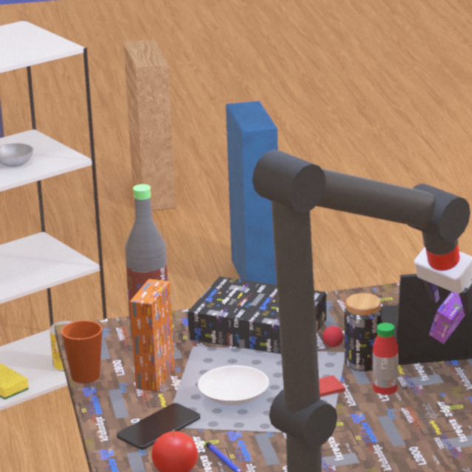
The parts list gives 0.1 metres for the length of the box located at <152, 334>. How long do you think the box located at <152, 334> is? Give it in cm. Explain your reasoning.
Physical size = 10.0 cm (from the question)
Answer: 10.0 cm
